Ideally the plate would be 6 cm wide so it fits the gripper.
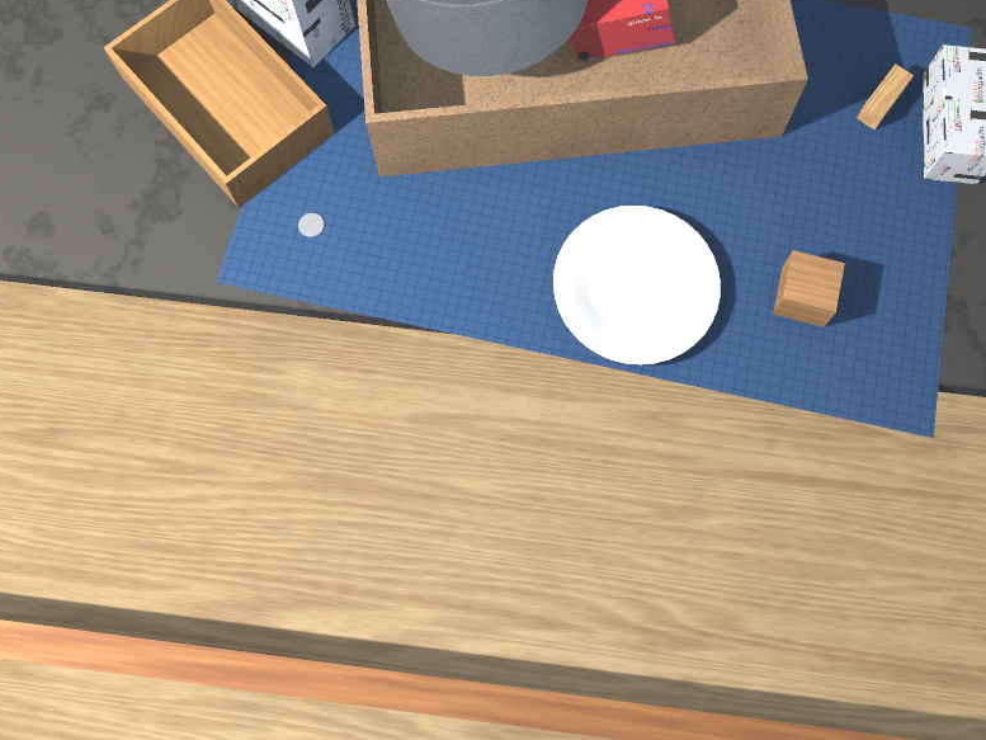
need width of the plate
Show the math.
Depth ≈ 114.1 cm
Edge pixels: (553, 284), (720, 284)
Size in pixels = 720 - 553 = 167 px
Focal length ≈ 1230 px
Physical size = depth * size in pixels / focal length = 114.1 * 167 / 1230 = 15.5 cm
